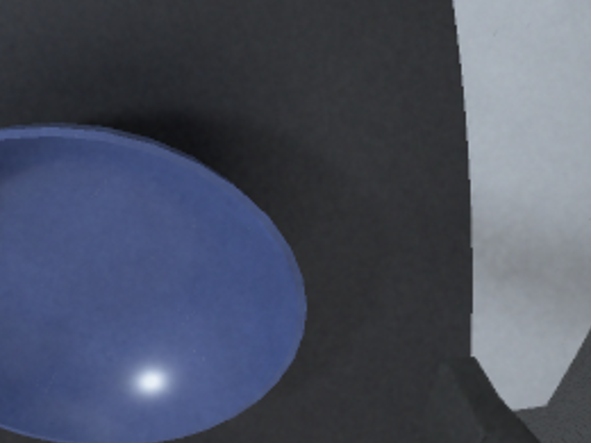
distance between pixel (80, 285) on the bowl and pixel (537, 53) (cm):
21.2
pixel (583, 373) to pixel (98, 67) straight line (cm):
203.5
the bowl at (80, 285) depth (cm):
26.5
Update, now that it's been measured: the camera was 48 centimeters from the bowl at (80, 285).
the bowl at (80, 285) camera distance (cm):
48
